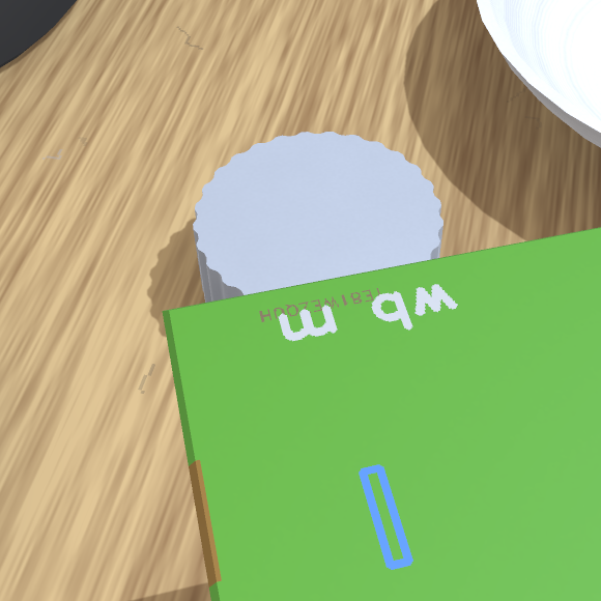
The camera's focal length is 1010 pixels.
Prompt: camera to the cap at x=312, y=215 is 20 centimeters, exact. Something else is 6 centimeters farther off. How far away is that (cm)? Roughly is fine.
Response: 26 centimeters.

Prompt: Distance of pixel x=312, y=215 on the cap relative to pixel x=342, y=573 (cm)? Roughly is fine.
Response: 11 centimeters.

